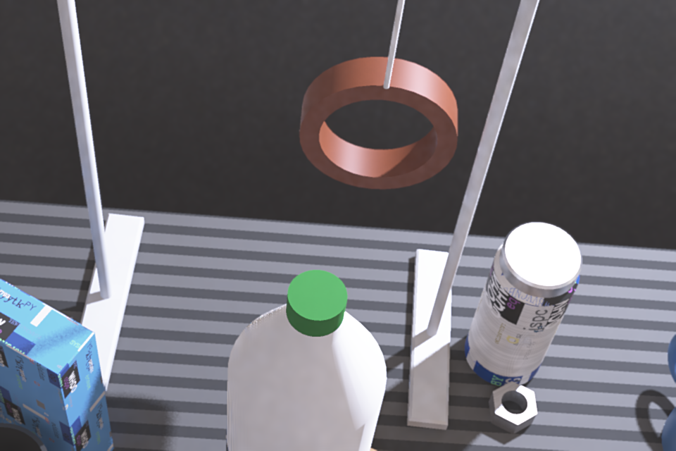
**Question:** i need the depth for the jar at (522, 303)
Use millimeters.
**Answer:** 807 millimeters

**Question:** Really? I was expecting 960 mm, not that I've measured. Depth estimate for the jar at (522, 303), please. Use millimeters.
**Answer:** 807 millimeters

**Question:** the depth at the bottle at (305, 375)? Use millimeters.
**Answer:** 592 millimeters

